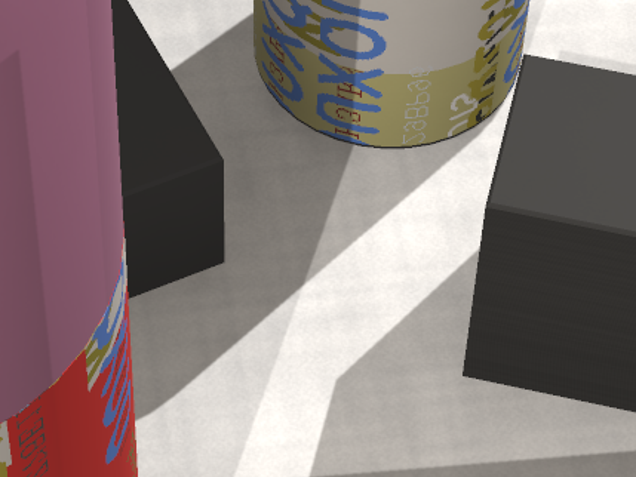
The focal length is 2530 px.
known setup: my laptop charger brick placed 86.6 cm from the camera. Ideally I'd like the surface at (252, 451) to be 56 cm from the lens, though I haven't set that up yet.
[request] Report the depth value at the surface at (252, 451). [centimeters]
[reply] approximately 55.9 cm
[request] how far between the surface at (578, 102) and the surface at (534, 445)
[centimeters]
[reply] approximately 7.9 cm
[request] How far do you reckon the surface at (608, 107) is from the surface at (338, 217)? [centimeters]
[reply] approximately 8.6 cm
